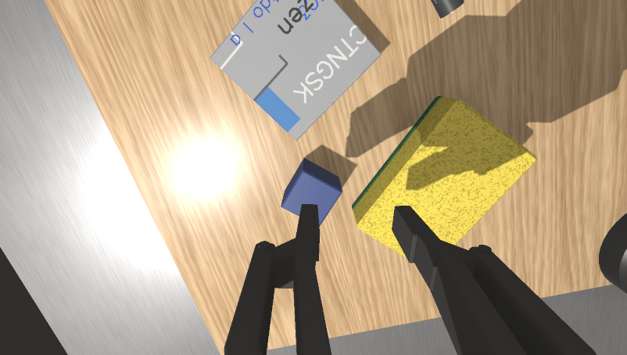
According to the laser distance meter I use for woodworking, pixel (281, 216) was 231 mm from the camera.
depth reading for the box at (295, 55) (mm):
171
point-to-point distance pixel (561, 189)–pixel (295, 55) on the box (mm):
220
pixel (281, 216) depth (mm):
231
